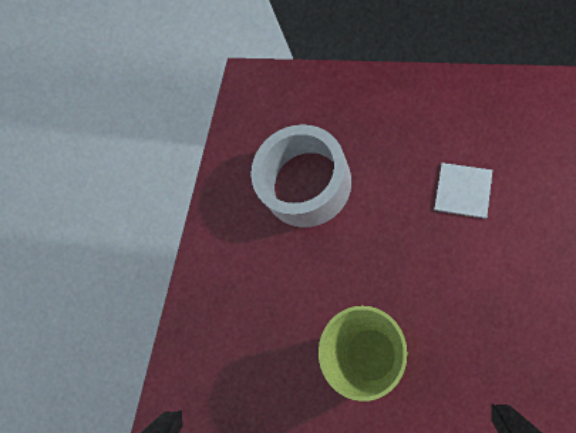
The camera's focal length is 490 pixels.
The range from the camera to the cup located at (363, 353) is 48 centimeters.
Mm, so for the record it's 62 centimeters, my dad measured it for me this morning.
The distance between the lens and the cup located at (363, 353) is 62 centimeters.
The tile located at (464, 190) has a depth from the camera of 64 centimeters.
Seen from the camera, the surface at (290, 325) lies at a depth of 66 centimeters.
